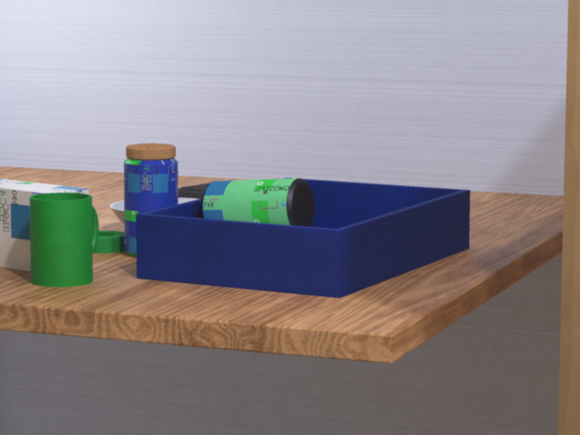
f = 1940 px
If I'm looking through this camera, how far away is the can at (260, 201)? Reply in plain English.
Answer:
The depth is 7.4 feet.
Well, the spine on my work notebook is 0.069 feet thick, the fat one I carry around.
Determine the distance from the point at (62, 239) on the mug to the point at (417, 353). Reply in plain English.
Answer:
~3.4 feet
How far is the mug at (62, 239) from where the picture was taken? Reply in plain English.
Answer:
Estimated at 7.1 feet.
